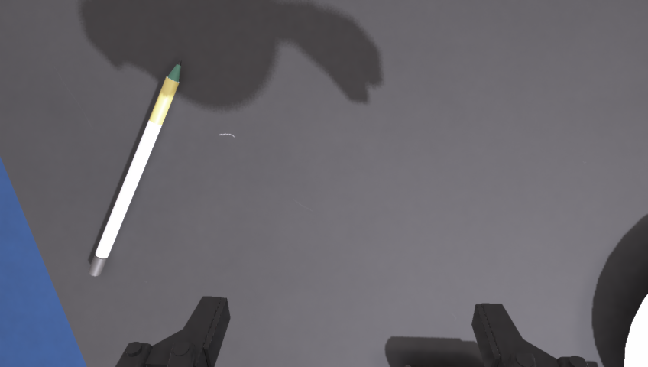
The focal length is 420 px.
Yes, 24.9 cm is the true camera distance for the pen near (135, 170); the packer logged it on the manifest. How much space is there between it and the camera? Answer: 24.9 cm
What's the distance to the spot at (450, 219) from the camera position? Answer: 23.3 cm
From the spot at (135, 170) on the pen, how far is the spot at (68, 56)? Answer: 7.9 cm
